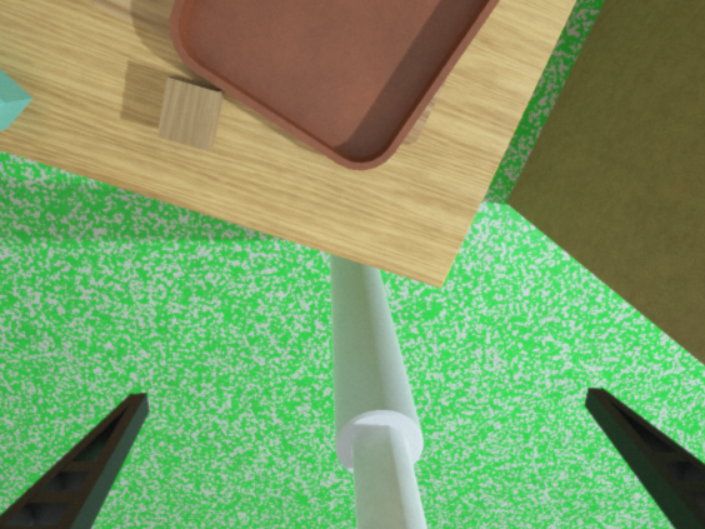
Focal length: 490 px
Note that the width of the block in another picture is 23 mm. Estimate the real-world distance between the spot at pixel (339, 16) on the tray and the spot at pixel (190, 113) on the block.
132 mm
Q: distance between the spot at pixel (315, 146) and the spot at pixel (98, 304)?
1042 mm
